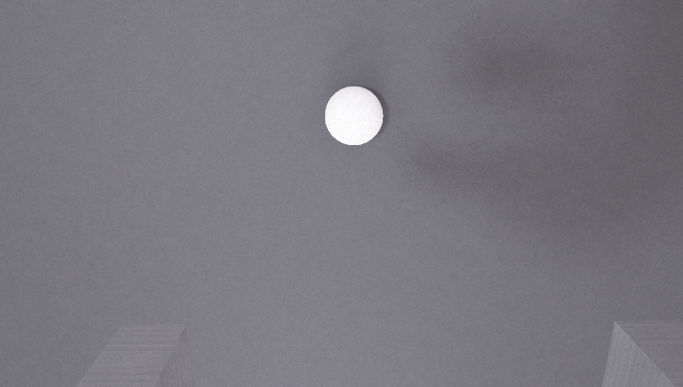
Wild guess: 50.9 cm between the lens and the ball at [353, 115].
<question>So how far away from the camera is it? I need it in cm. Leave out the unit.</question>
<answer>35.7</answer>
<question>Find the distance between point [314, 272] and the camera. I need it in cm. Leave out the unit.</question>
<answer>44.6</answer>
